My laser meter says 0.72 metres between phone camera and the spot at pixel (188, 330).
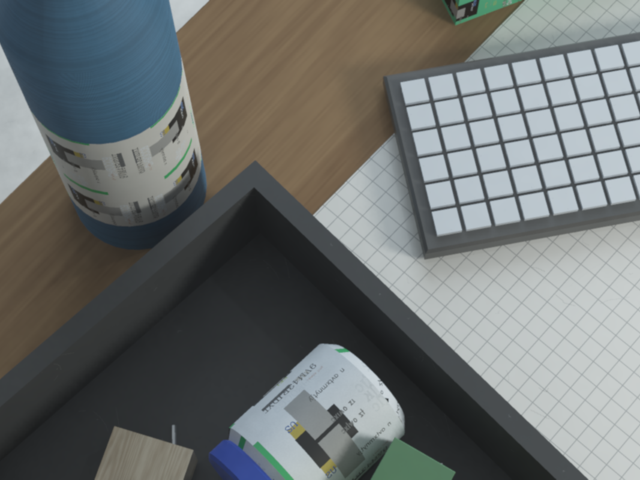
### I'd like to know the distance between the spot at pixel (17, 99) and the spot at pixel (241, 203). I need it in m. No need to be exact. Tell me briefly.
Straight line: 1 metre.

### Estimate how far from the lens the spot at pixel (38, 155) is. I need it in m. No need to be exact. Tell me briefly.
That's 1.59 metres.

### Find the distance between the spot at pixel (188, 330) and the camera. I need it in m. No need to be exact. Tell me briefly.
The depth is 0.72 metres.

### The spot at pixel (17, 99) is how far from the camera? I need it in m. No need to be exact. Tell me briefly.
That's 1.62 metres.

